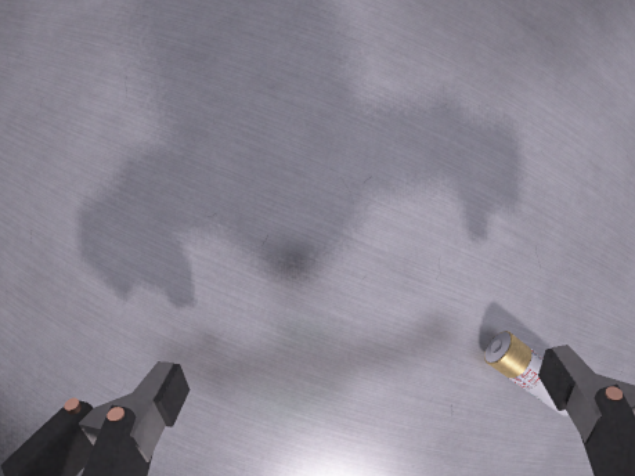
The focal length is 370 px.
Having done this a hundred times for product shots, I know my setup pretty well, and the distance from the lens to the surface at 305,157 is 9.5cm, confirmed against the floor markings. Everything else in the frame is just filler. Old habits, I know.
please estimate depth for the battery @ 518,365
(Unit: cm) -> The camera is separated from the battery @ 518,365 by 8.3cm.
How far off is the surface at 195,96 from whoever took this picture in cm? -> The camera sees the surface at 195,96 at a depth of 9.5cm.
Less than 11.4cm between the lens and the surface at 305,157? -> yes
